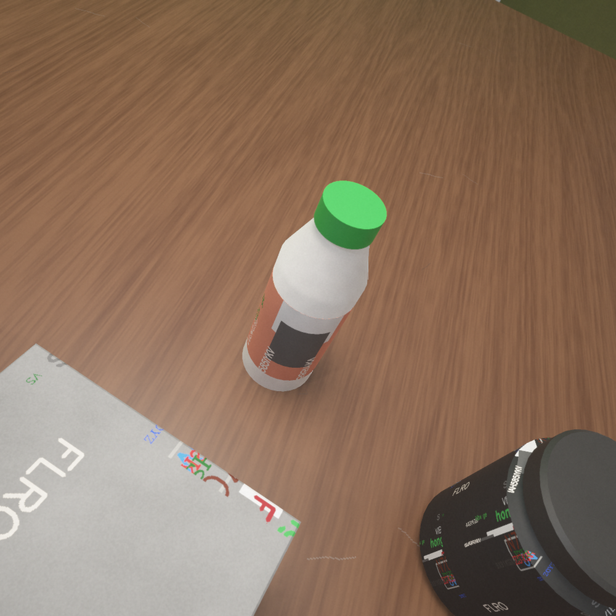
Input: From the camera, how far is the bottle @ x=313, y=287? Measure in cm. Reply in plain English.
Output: The depth of the bottle @ x=313, y=287 is 22.7 centimetres.
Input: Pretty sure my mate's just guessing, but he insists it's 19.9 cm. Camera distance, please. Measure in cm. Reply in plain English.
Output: The bottle @ x=313, y=287 is at a depth of 22.7 centimetres.
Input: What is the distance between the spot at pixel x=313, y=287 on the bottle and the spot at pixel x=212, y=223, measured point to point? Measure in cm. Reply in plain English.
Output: Going straight from the spot at pixel x=313, y=287 on the bottle to the spot at pixel x=212, y=223 covers 17.1 centimetres.
